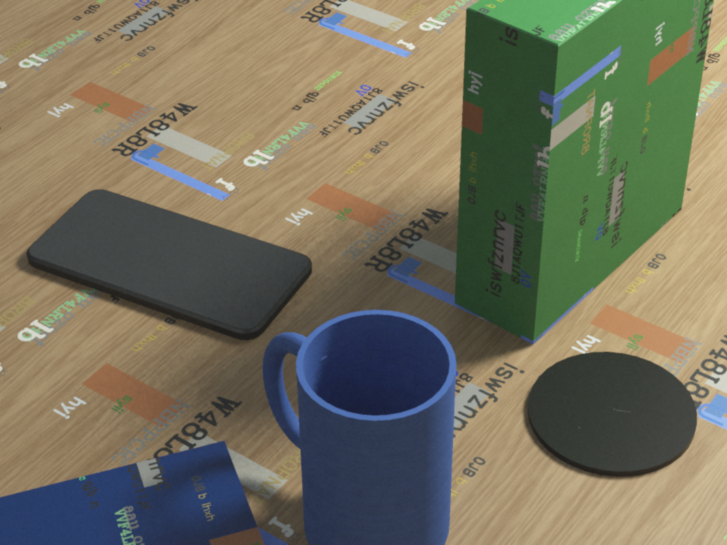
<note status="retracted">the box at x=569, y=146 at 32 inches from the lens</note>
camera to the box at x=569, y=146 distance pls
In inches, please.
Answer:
31.5 inches
